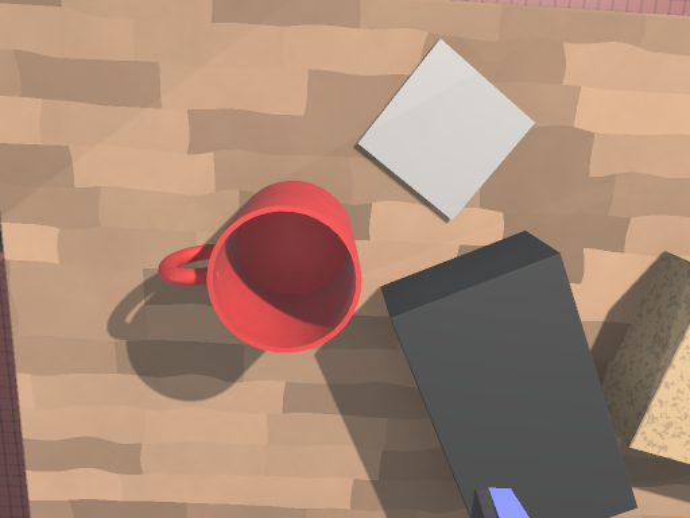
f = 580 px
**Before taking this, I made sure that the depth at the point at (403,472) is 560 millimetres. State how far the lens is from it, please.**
560 millimetres.

